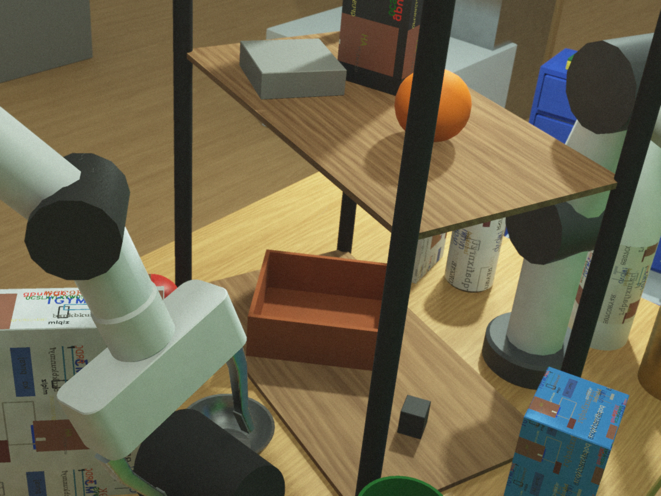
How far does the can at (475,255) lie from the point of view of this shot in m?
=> About 1.176 m.
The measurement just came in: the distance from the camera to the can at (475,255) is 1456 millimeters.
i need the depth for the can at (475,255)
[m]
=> 1.456 m, as you mentioned.
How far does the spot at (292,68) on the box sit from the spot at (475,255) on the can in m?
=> It comes to 0.501 m.
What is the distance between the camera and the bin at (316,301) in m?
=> Depth: 1.423 m.
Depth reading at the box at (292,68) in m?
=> The depth is 1.105 m.
